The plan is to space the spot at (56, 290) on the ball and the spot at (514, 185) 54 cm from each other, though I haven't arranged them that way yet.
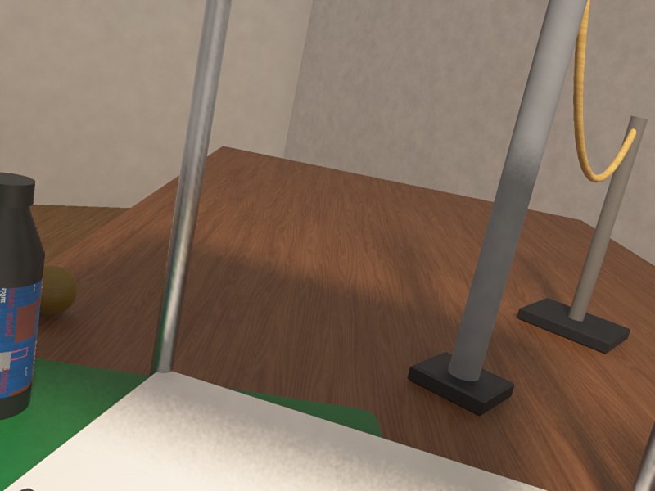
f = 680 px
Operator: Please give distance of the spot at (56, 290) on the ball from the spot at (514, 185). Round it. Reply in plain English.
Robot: Just about 37 cm.
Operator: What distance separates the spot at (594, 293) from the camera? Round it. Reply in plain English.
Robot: Around 101 cm.
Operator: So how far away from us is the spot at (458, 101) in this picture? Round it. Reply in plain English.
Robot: It's 314 cm away.
